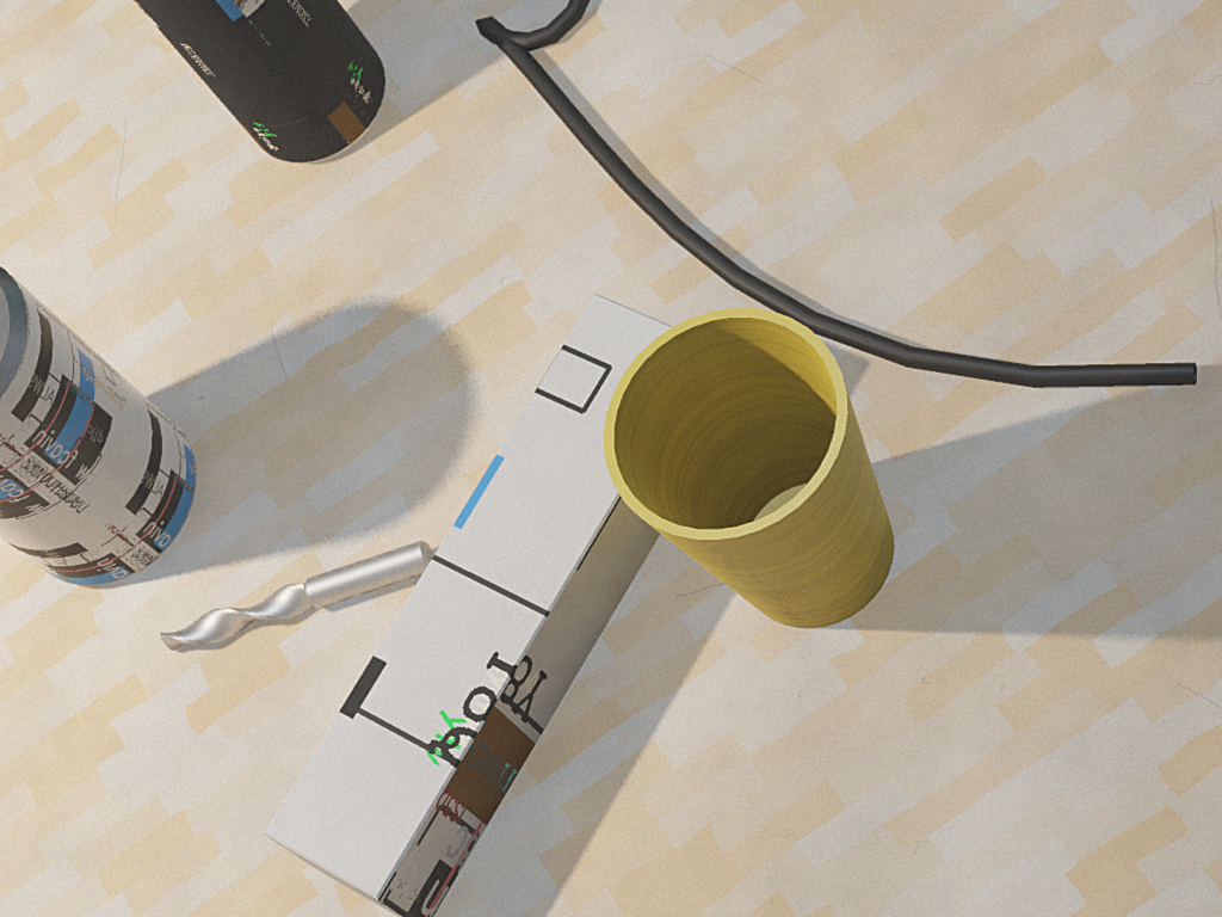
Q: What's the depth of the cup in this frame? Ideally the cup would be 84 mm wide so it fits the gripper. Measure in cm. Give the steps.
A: Physical size ≈ 6.7 cm
Edge pixels: (636, 513), (862, 437)
Size in pixels = sqrt((862 - 636)^2 + (513 - 437)^2) = 238 px
Focal length ≈ 2870 px
Depth = focal length * physical size / size in pixels = 2870 * 6.7 / 238 = 80.8 cm
